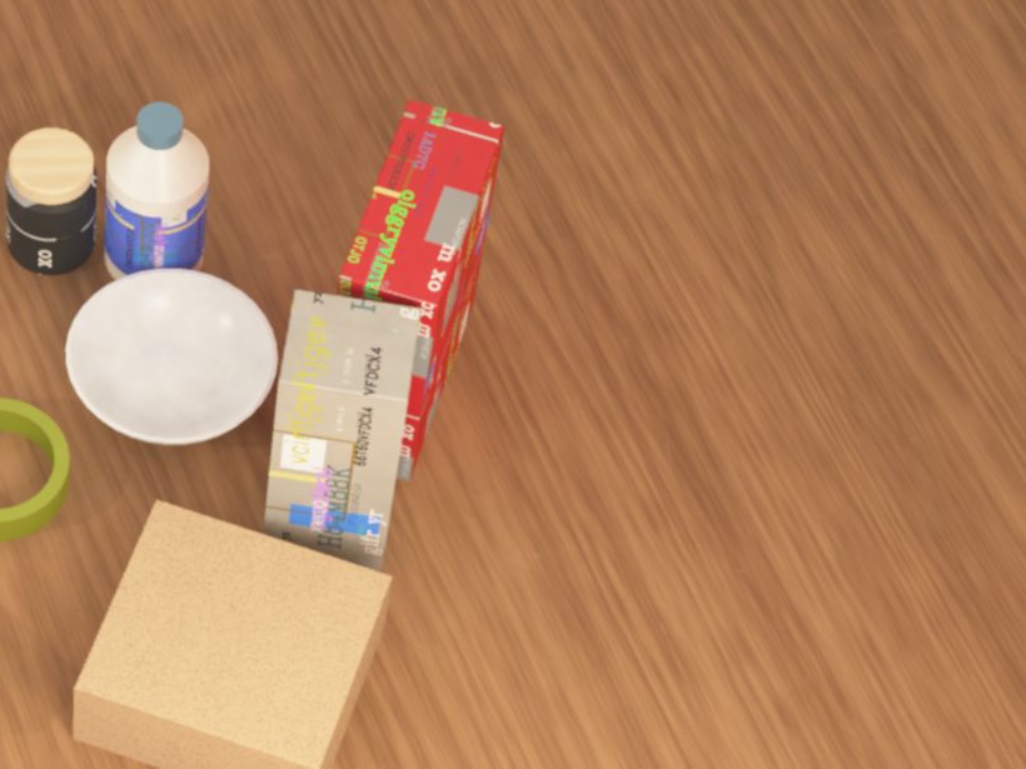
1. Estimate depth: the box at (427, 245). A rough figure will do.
2.1 metres
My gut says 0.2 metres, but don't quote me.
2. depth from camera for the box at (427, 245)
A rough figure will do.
2.1 metres
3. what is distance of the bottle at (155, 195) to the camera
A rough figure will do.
2.2 metres
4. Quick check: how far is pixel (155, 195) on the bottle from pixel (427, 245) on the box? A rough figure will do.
0.2 metres
